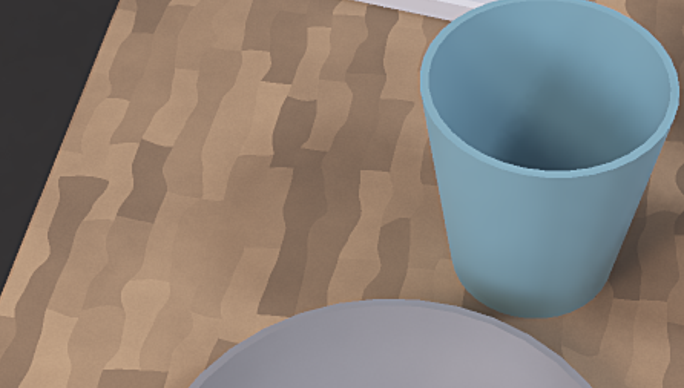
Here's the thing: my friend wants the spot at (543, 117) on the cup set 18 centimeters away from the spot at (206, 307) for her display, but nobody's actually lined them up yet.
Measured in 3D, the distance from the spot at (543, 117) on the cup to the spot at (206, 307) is 15 centimeters.
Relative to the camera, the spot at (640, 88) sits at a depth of 55 centimeters.
